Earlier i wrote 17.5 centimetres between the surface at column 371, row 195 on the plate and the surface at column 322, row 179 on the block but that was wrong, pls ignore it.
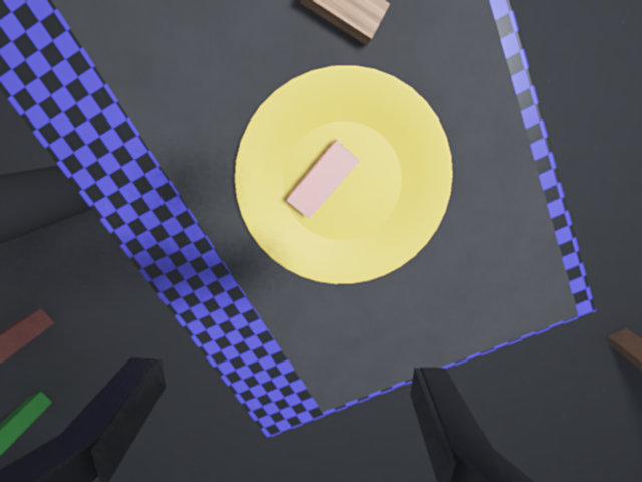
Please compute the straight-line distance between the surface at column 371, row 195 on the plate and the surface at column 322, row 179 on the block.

approx. 7 centimetres

